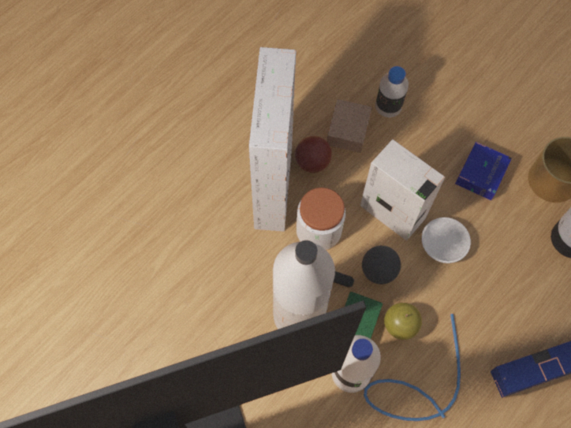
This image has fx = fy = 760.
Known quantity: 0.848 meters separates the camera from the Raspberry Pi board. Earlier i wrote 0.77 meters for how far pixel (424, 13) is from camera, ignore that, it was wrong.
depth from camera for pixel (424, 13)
about 1.544 meters

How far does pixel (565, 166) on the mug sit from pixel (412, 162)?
about 0.366 meters

